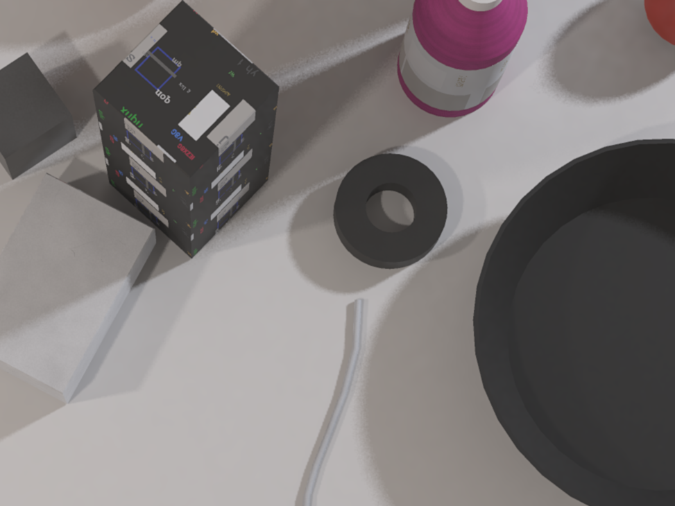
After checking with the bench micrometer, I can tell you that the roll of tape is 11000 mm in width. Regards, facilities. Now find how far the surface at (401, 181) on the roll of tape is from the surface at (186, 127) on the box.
Approx. 221 mm
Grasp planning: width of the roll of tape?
I think there's been a mix-up: it looks like 70 mm, not 11000 mm.
